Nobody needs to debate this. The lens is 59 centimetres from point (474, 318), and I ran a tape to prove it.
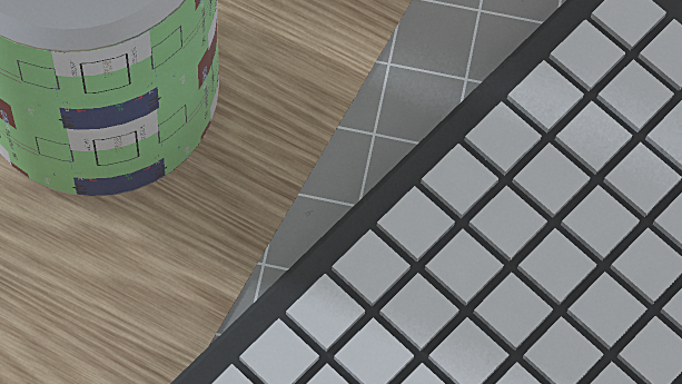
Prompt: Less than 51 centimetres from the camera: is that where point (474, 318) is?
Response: no

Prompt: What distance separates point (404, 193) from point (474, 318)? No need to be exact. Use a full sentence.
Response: In the real scene, point (404, 193) and point (474, 318) are separated by 4 centimetres, point to point.

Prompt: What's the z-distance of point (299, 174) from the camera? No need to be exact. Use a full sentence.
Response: The scene depth at point (299, 174) is 62 centimetres.

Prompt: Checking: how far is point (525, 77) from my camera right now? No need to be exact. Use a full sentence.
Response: Measured from the camera, point (525, 77) is 62 centimetres away.

